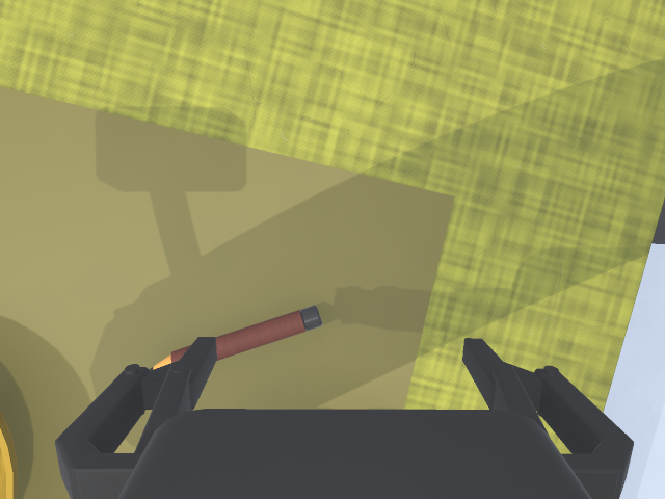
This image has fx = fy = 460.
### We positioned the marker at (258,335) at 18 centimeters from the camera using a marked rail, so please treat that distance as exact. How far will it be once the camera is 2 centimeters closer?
Going by the figure you gave, it's 16 centimeters.

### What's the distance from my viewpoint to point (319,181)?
The camera is 19 centimeters from point (319,181).

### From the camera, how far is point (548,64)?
The camera is 19 centimeters from point (548,64).

